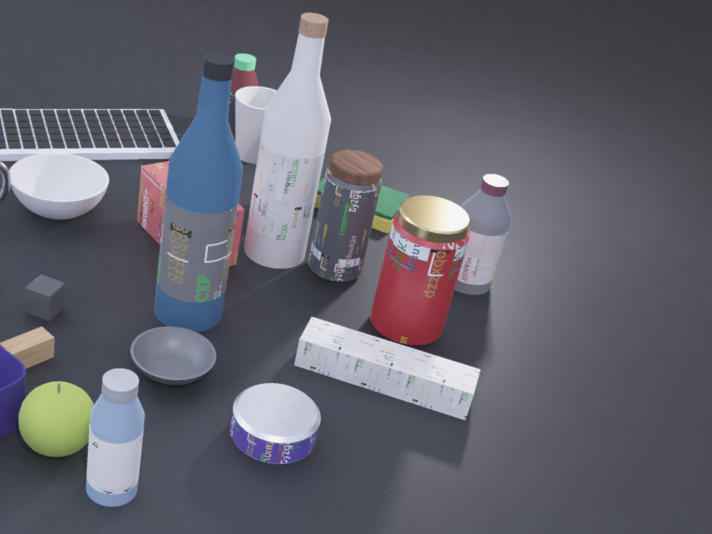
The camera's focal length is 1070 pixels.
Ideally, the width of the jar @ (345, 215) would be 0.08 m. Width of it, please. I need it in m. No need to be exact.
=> 0.06 m
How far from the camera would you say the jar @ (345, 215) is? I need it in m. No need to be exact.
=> 1.22 m
